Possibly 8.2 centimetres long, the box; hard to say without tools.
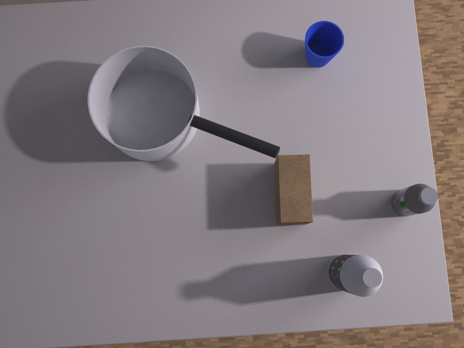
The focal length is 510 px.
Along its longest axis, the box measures 12.6 centimetres.
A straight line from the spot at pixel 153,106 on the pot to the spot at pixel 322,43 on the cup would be 37.1 centimetres long.
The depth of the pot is 103.9 centimetres.
